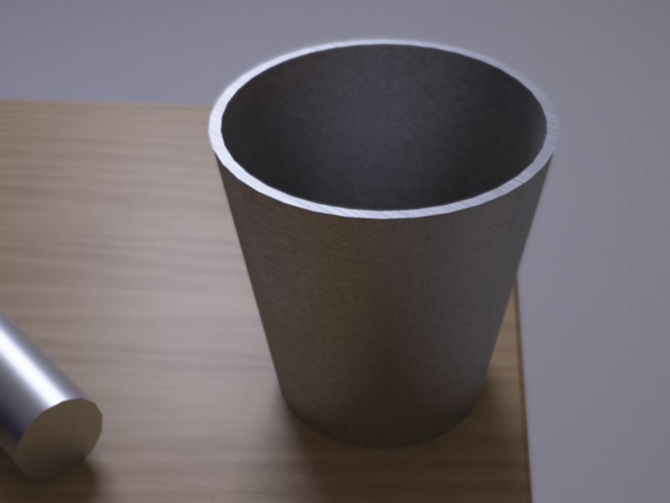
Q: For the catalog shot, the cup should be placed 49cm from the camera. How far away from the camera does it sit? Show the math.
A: Actual size ≈ 8.0 cm
Endpoints: (225, 192), (514, 280)
Apparent size = sqrt((514 - 225)^2 + (280 - 192)^2) = 302 px
Focal length ≈ 1100 px
Distance = focal length * actual size / apparent size = 1100 * 8.0 / 302 = 29.1 cm
